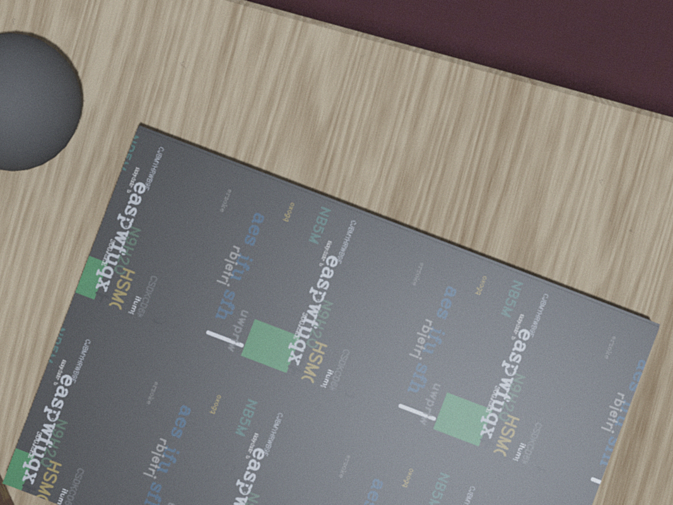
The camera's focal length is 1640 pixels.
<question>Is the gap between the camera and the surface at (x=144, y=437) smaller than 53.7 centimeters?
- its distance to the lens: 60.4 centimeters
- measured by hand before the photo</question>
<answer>No</answer>
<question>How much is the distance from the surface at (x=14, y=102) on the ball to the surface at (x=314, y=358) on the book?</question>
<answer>Around 14.2 centimeters</answer>
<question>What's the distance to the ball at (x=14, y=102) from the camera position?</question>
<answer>Around 57.4 centimeters</answer>
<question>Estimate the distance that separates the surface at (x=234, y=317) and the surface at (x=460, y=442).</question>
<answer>Around 9.5 centimeters</answer>
